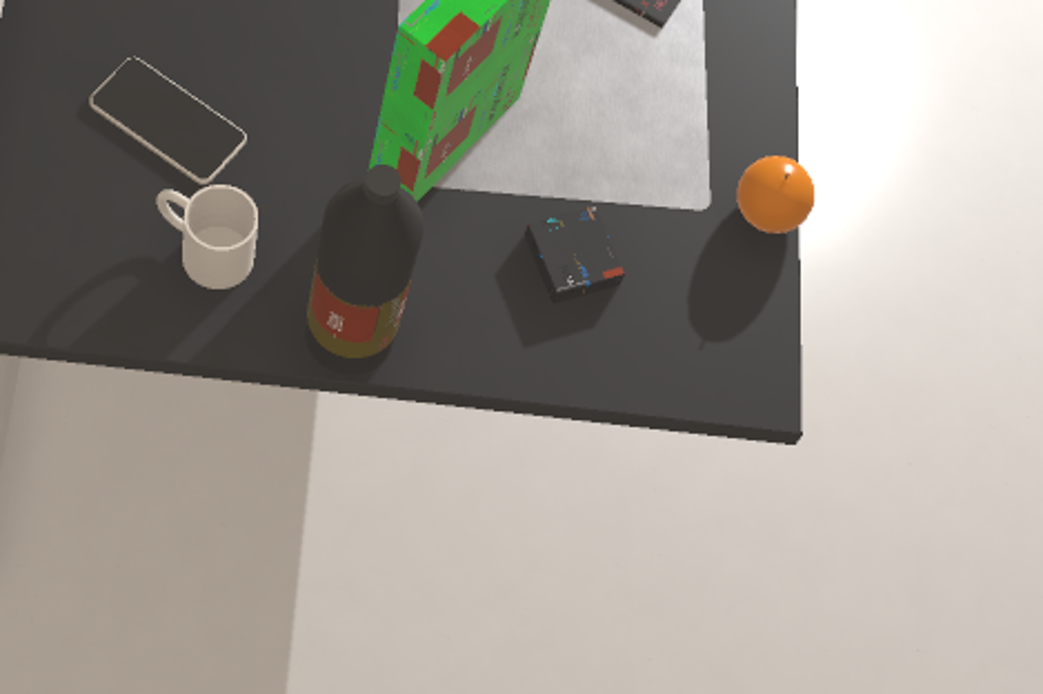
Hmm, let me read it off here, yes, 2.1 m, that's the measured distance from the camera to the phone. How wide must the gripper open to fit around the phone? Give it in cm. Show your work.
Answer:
Depth = 210.0 cm (given)
Edge pixels: (149, 146), (186, 93)
Span in the image = √((186 - 149)² + (146 - 93)²) = 65 px
Focal length ≈ 2070 px
Real span = depth × span in the image / focal length = 210.0 × 65 / 2070 = 6.6 cm
